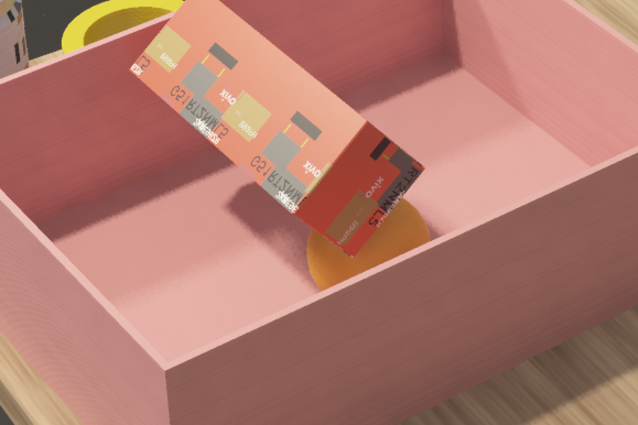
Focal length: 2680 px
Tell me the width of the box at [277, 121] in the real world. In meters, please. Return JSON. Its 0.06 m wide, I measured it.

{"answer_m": 0.06}

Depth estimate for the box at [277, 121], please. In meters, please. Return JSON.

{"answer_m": 1.41}

